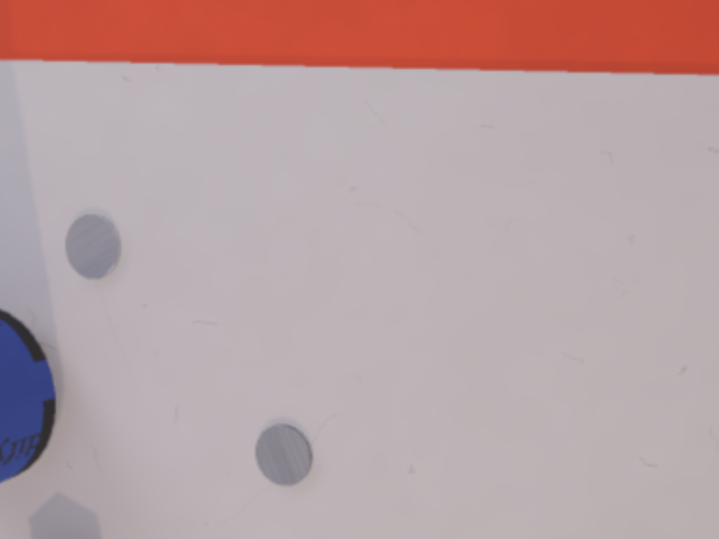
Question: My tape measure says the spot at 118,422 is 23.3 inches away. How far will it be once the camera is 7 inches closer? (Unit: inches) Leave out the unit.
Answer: 16.3

